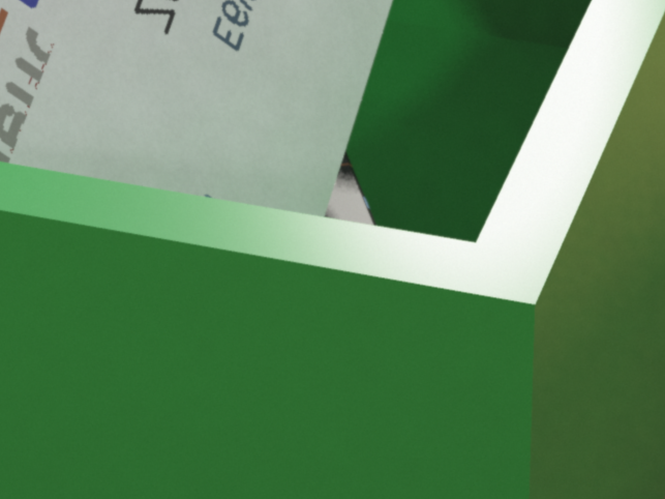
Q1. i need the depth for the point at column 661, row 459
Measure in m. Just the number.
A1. 0.589

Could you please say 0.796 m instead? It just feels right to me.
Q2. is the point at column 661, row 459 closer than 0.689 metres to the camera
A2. Yes.

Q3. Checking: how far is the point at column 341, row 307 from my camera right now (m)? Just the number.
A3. 0.46

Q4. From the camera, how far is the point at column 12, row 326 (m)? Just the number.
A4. 0.481

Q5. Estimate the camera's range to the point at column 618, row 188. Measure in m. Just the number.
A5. 0.498

